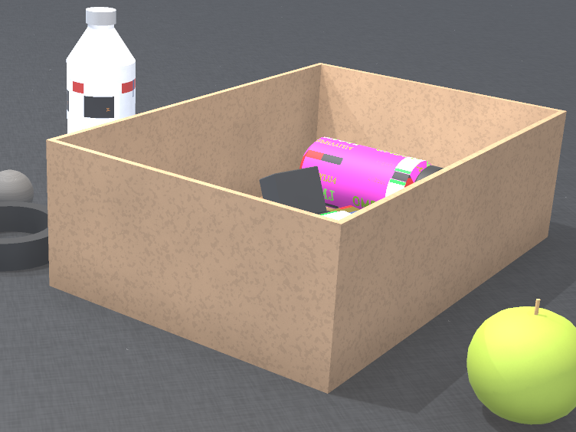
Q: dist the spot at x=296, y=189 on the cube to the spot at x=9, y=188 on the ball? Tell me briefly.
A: About 26.2 cm, straight-line.
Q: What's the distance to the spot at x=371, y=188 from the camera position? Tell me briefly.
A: It's 96.4 cm away.
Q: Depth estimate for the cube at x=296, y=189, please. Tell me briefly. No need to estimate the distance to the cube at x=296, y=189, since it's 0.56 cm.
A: That 0.56 cm doesn't fit this picture. I'd estimate 90.8 cm.
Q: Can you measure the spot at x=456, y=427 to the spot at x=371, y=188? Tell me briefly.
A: Looks like 31.2 cm.
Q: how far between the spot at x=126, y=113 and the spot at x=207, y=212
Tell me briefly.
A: About 38 cm, straight-line.
